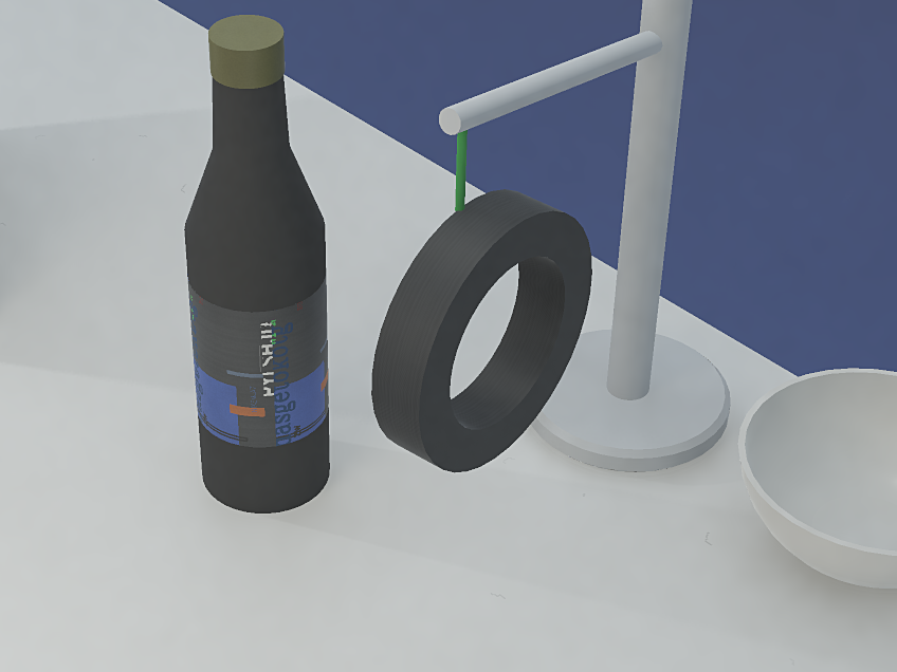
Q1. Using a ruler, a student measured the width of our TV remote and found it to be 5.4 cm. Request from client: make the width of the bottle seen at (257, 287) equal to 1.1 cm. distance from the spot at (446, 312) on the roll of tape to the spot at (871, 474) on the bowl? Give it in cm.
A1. 27.8 cm

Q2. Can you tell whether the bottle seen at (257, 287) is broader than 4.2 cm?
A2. yes

